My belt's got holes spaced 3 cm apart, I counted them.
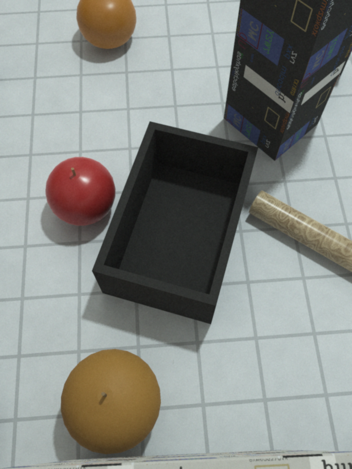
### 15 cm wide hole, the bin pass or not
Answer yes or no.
yes

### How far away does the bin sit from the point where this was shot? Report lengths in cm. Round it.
It's roughly 47 cm from the lens.

